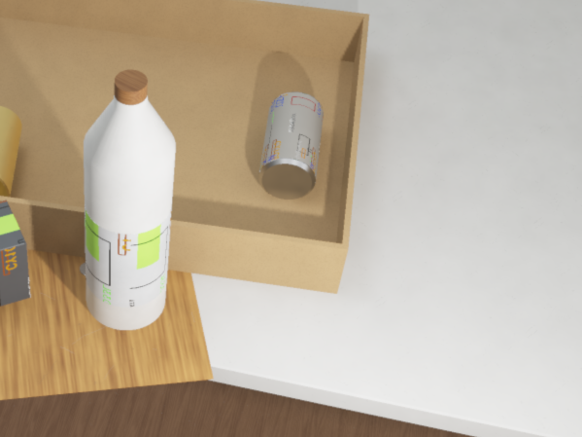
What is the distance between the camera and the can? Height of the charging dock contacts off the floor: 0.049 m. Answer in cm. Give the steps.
Physical span ≈ 6.4 cm
Endpoints: (264, 142), (319, 149)
Span in pixels = √((319 - 264)² + (149 - 142)²) = 55 px
Focal length ≈ 1200 px
Depth = focal length · physical span / span in pixels = 1200 · 6.4 / 55 = 139.6 cm
